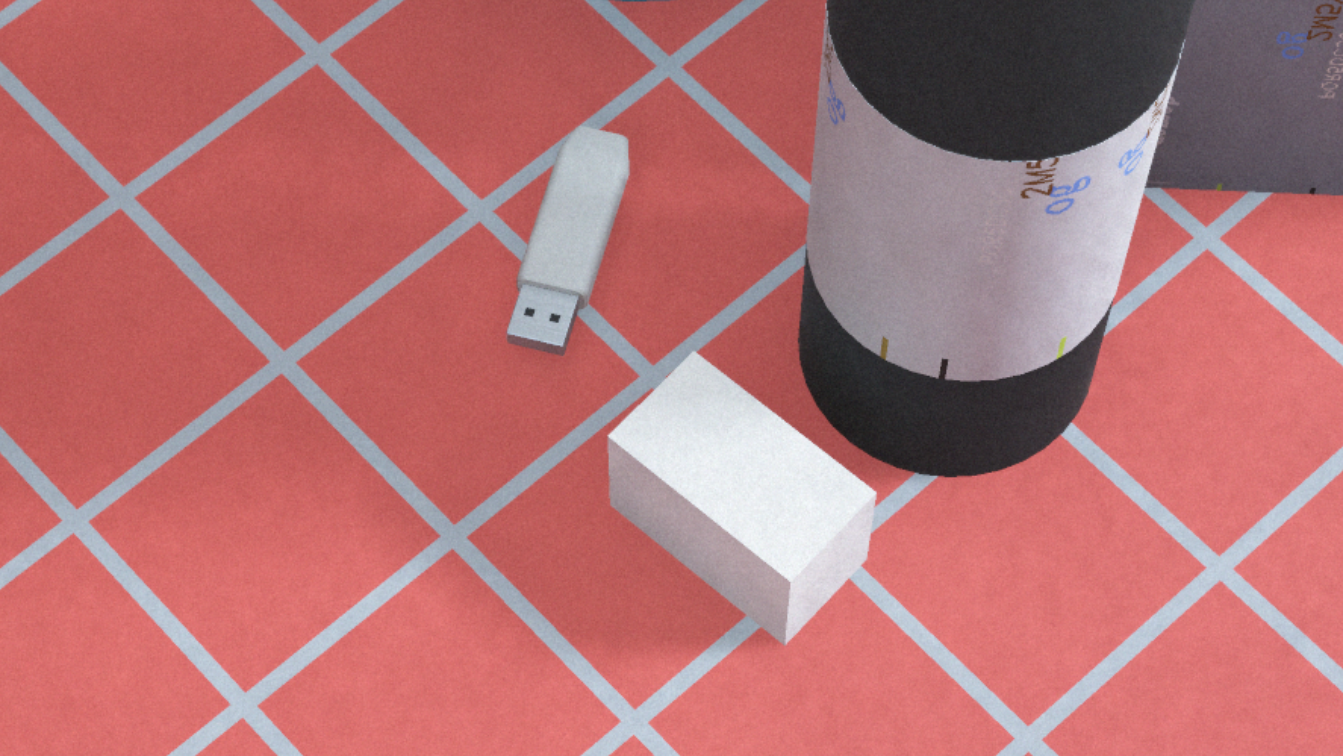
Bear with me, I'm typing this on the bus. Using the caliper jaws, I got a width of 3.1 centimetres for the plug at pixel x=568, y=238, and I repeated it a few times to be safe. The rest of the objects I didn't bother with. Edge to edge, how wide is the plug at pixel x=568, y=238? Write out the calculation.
Physical size ≈ 3.1 cm (from the question)
No estimate is needed, so the answer is 3.1 cm.
